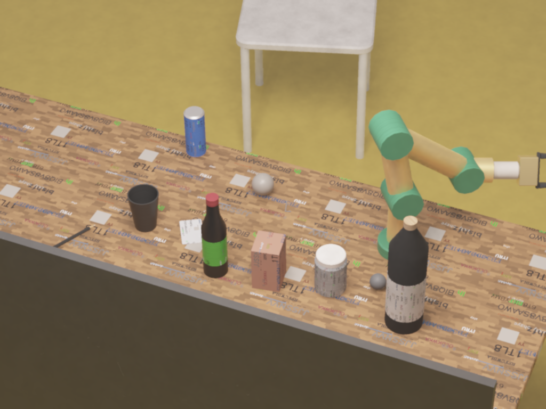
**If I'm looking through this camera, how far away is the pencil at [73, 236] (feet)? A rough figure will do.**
12

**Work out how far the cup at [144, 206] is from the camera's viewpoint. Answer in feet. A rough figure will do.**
12

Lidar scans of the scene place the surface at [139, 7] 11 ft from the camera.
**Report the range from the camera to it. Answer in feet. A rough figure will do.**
11

